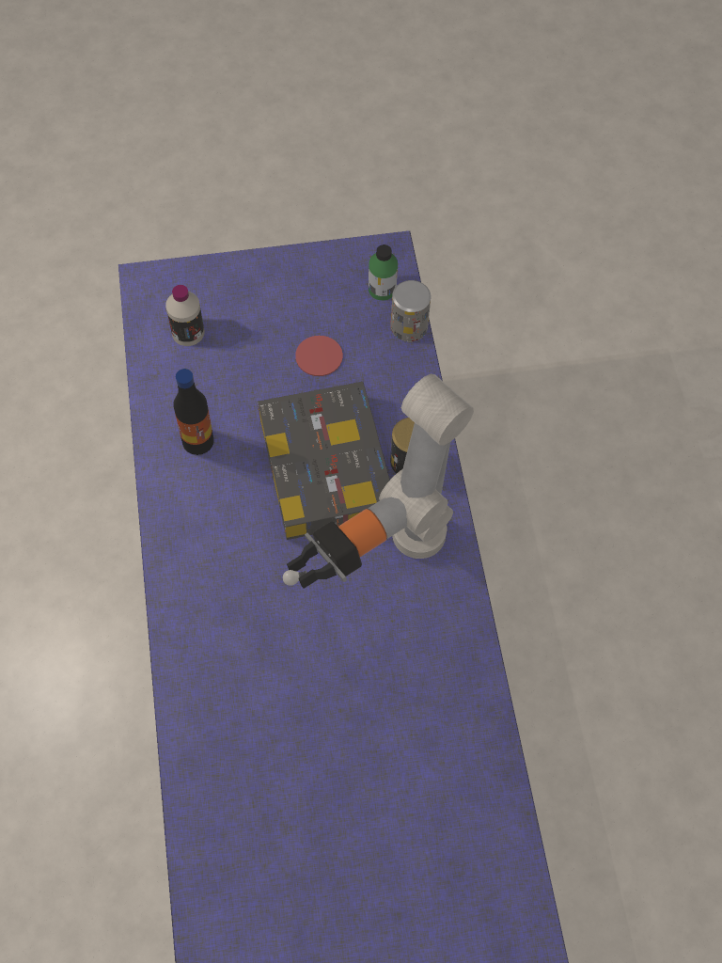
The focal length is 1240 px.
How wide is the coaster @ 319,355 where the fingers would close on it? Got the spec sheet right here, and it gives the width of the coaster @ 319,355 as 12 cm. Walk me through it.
Real size ≈ 12.0 cm (from the question)
No estimate is needed, so the answer is 12.0 cm.
